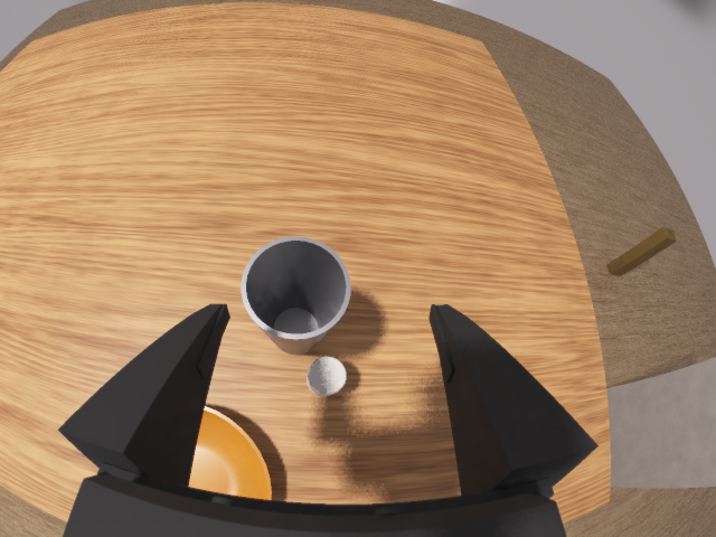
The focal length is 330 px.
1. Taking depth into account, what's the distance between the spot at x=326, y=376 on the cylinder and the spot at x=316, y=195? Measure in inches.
Looks like 8 in.
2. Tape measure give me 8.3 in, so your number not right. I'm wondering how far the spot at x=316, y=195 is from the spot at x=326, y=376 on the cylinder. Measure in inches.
Straight line: 8.3 in.
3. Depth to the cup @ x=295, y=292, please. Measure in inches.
Depth: 10.8 in.
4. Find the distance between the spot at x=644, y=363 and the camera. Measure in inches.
It's 57.4 in away.
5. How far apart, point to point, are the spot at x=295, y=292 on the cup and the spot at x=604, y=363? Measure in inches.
Straight line: 74.6 in.
